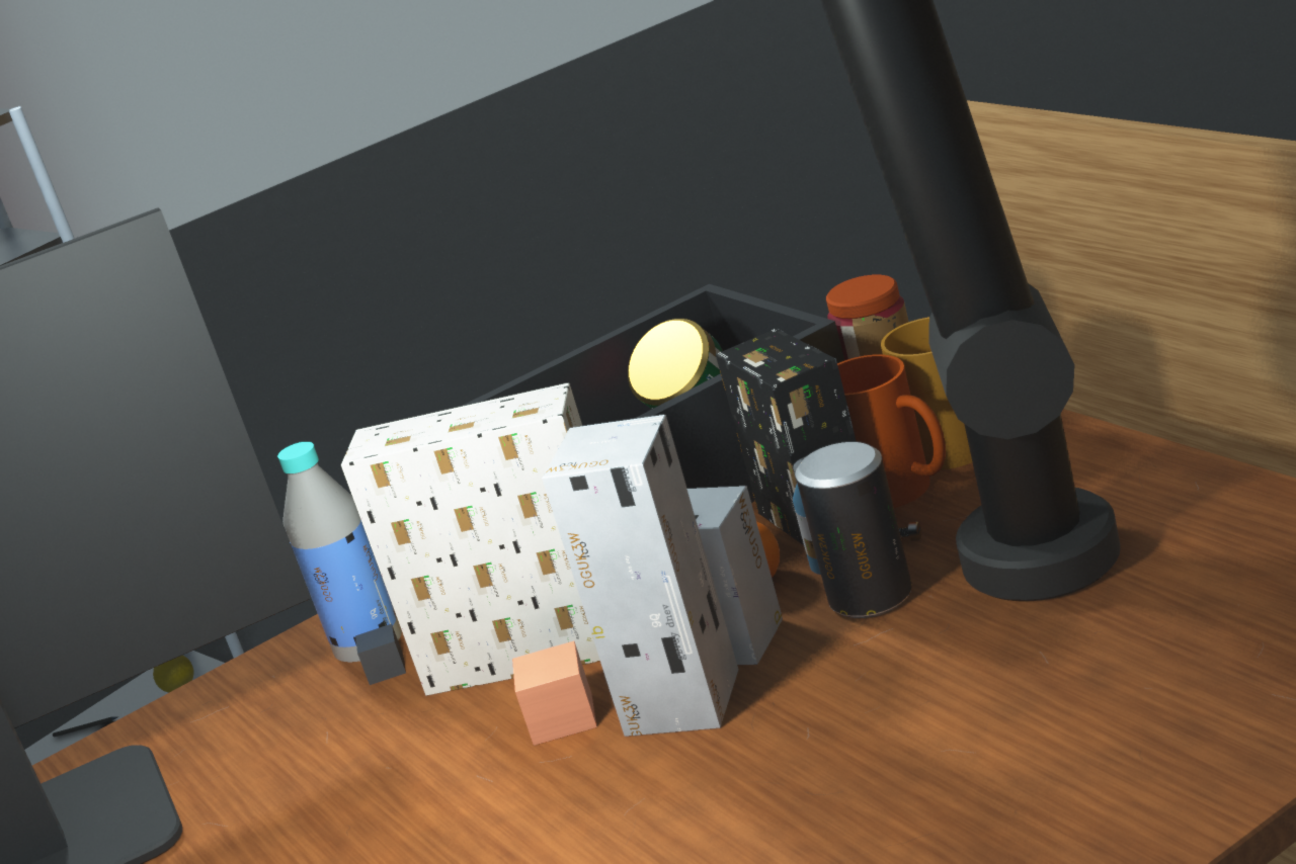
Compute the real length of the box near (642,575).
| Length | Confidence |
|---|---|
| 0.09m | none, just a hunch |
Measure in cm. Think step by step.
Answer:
Distance: about 139.3 cm
Opposite edges: (597, 423), (685, 731)
Size in the image = sqrt((685 - 597)^2 + (731 - 423)^2) = 320 px
Focal length: about 1950 px
True size = distance * size in the image / focal length = 139.3 * 320 / 1950 = 22.9 cm
